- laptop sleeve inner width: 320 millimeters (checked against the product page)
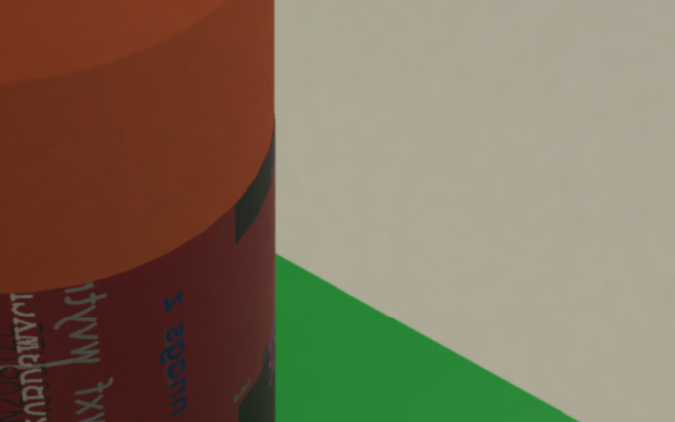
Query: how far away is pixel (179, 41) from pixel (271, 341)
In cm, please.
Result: About 7.9cm
